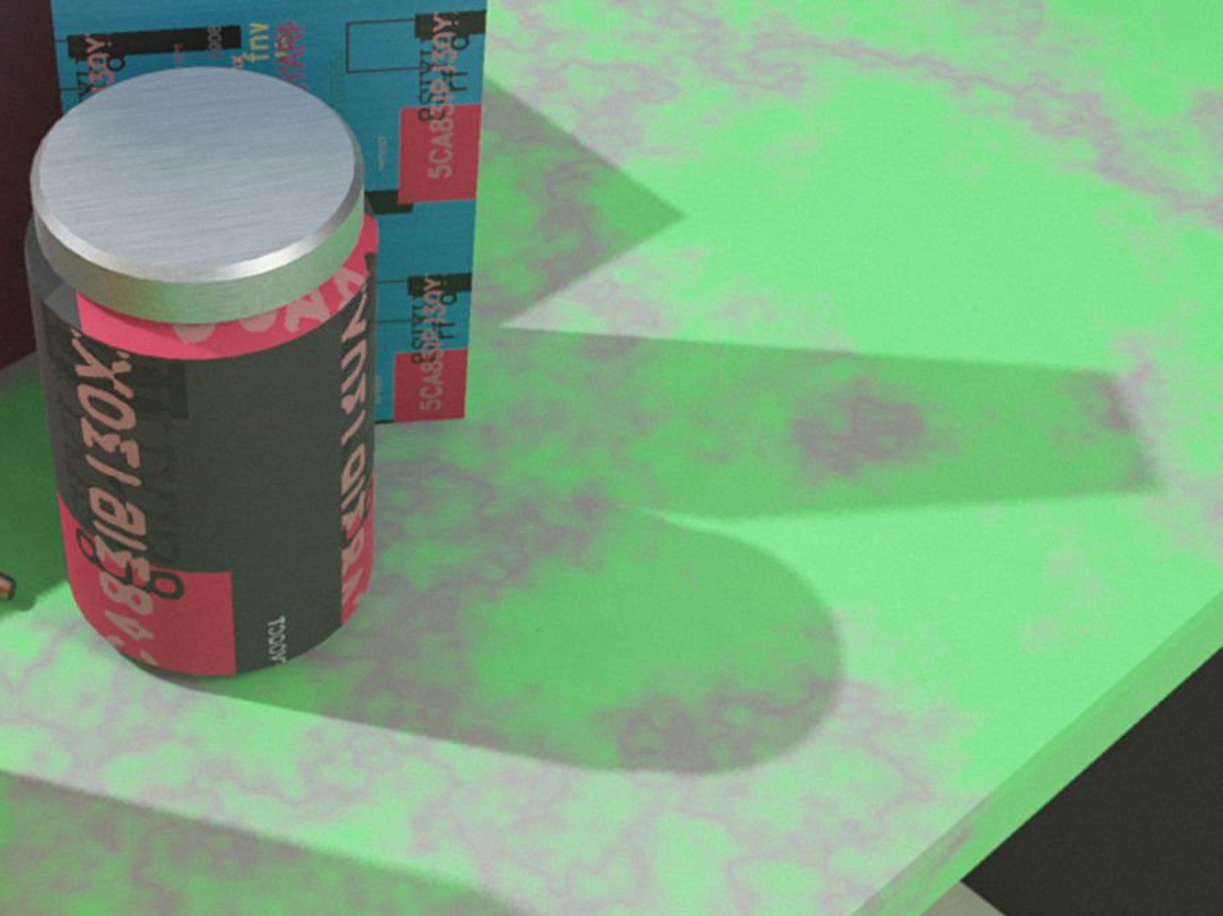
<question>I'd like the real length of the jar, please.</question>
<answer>14 centimetres</answer>
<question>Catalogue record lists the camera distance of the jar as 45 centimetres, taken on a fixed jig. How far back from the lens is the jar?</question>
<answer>45 centimetres</answer>
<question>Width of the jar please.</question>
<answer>6.7 centimetres</answer>
